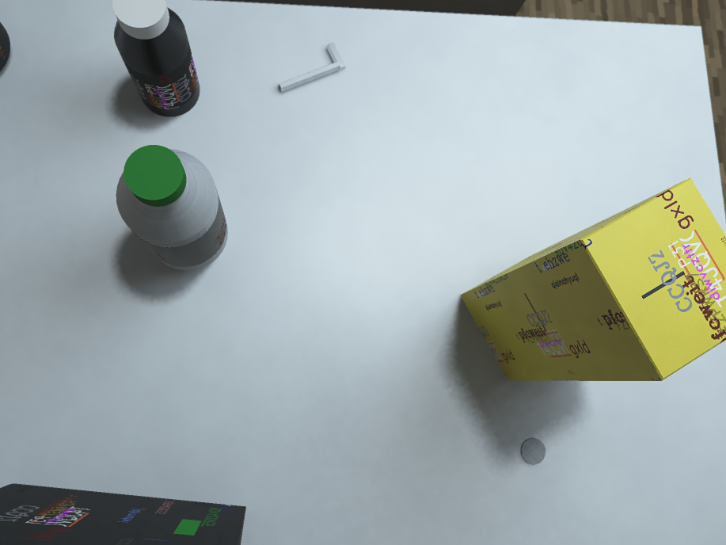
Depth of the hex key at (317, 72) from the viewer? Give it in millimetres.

Maybe 497 mm.

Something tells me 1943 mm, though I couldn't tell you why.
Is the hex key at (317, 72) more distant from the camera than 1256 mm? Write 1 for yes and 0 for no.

0

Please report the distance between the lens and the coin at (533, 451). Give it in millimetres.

Depth: 475 mm.

